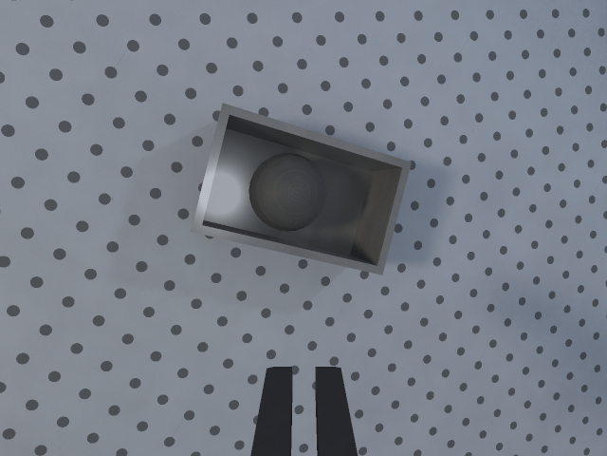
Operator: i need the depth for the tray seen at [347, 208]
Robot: Roughly 258 mm
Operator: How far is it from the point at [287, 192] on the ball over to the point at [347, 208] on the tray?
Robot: Roughly 65 mm
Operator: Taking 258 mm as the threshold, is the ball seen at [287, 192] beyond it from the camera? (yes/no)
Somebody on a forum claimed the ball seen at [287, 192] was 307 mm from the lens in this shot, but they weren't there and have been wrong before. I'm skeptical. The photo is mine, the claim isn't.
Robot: No
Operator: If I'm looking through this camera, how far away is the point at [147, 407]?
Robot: Roughly 241 mm
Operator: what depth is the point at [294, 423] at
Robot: Roughly 265 mm
